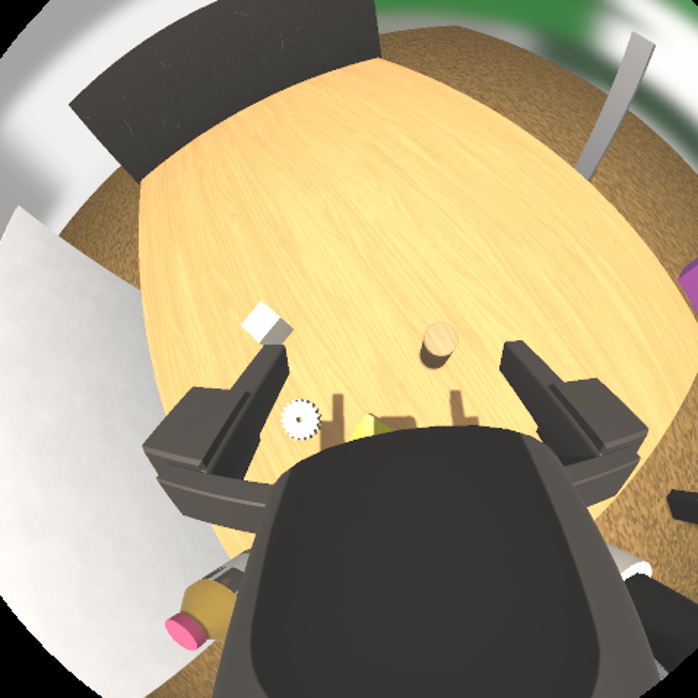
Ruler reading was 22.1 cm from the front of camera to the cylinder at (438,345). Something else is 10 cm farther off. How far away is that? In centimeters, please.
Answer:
32.1 cm
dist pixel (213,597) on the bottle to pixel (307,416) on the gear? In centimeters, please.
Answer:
19.9 cm
